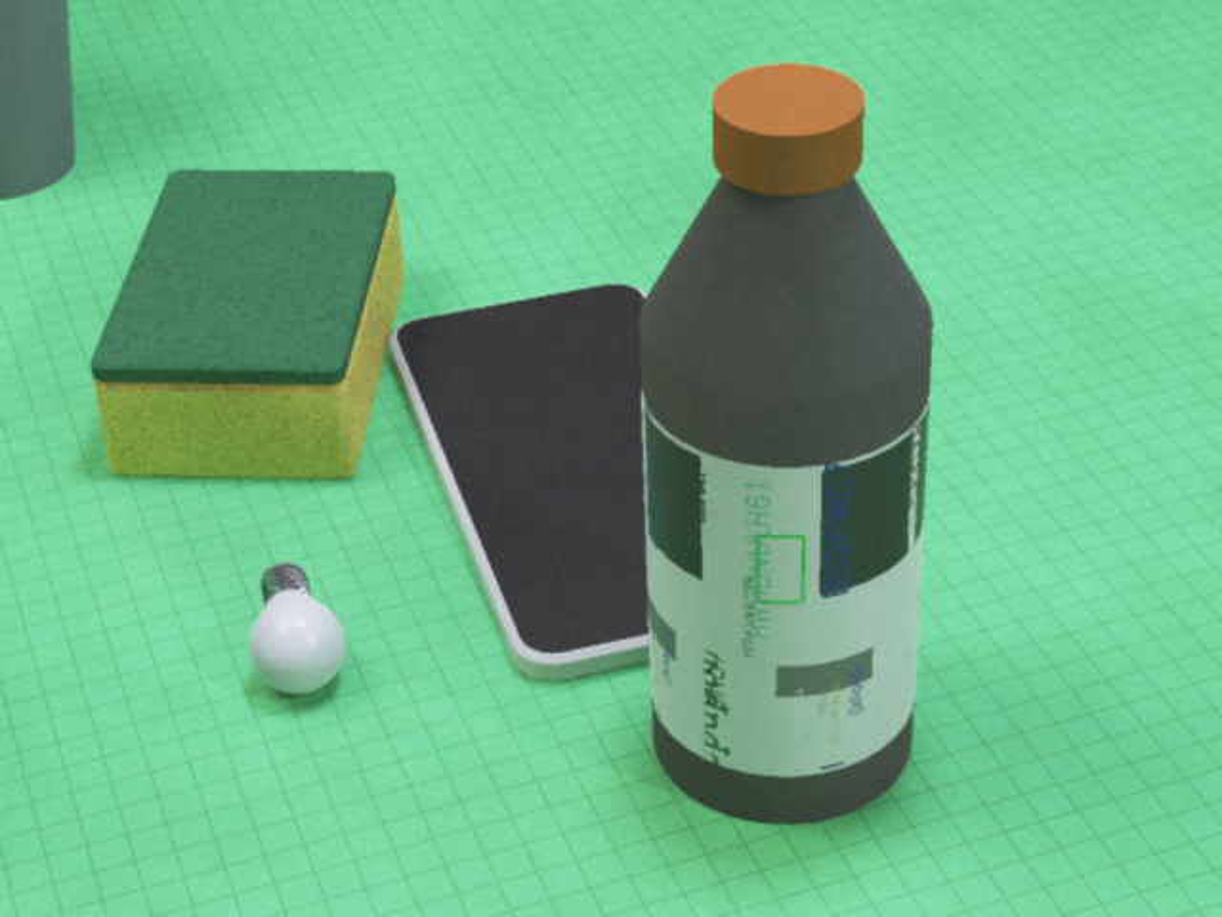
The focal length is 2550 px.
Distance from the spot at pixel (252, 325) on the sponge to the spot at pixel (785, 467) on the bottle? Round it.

I'd say 21 cm.

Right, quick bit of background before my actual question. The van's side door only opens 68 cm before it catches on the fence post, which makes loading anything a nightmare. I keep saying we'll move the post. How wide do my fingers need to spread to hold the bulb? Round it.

That'd be about 2 cm.

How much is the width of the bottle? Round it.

I'd put it at 6 cm.

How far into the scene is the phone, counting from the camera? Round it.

It's roughly 67 cm from the lens.

